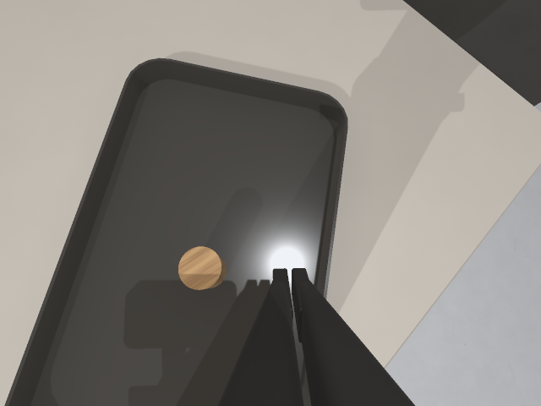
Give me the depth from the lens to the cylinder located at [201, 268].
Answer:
Approximately 173 mm
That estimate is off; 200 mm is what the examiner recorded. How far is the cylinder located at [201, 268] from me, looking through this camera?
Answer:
200 mm
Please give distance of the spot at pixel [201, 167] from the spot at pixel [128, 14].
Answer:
Approximately 195 mm
